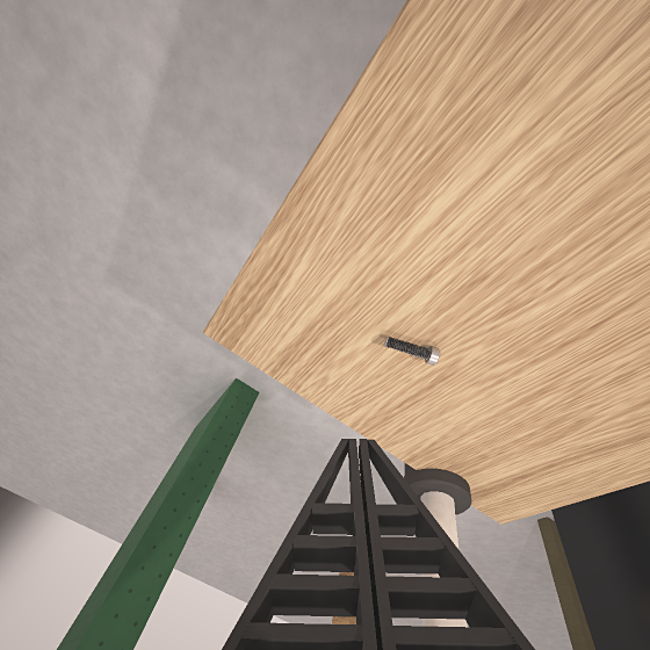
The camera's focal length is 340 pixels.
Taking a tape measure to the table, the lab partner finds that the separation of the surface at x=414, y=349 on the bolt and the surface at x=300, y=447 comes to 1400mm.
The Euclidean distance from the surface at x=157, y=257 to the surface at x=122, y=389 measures 813mm.
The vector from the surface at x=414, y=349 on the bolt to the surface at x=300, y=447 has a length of 1400mm.
